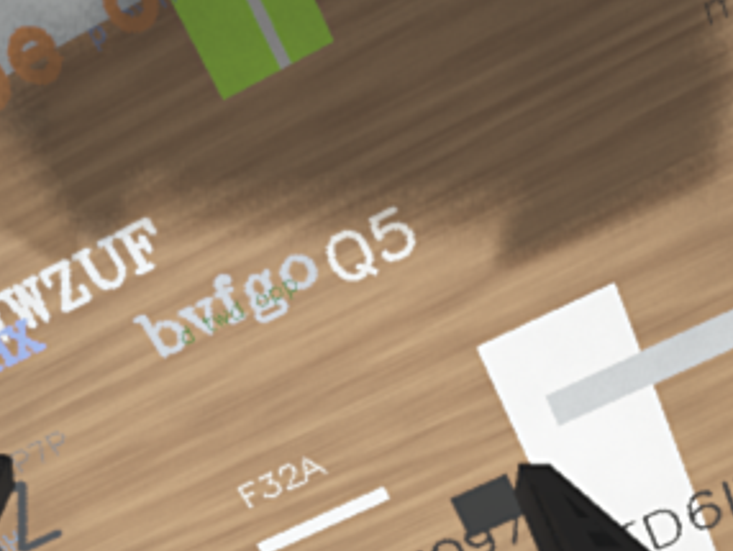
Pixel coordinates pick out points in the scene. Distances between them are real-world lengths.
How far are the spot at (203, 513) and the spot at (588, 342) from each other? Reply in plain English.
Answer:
roughly 8.7 centimeters
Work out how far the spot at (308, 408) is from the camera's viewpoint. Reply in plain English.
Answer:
About 18.7 centimeters.
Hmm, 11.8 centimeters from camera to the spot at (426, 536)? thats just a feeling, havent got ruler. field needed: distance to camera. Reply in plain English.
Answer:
Maybe 20 centimeters.
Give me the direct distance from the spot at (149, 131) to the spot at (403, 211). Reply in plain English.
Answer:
They're about 4.8 centimeters apart.
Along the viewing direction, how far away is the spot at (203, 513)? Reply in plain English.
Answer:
The spot at (203, 513) sits about 19.2 centimeters away.
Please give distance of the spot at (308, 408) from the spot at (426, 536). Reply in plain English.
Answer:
Estimated: 4.1 centimeters.
